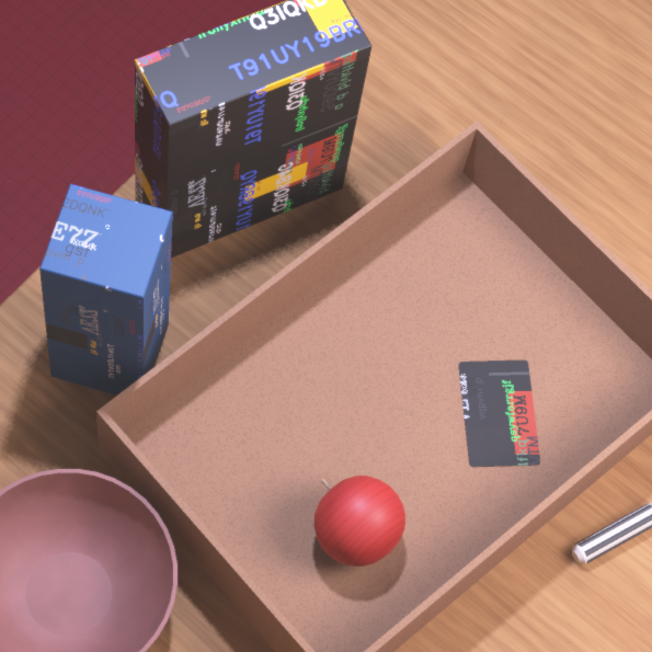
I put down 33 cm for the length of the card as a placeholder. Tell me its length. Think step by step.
Distance from the camera ≈ 150.9 cm
Edge pixels: (493, 360), (504, 465)
Size in the image = sqrt((504 - 493)^2 + (465 - 360)^2) = 106 px
Focal length ≈ 1970 px
Real size = distance from the camera * size in the image / focal length = 150.9 * 106 / 1970 = 8.1 cm
